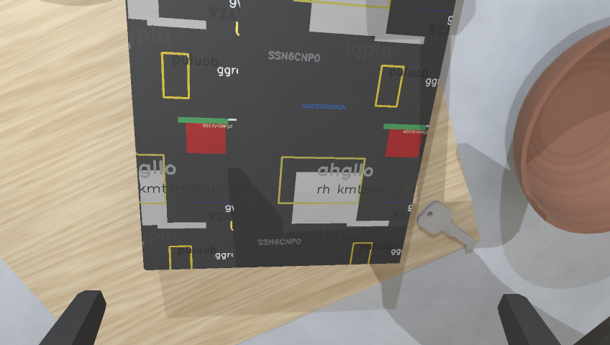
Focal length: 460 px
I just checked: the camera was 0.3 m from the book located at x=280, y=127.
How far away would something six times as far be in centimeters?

180cm

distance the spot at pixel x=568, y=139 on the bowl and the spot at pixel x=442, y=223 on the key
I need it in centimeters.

12.9cm

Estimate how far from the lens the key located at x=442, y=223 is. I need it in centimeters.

41cm

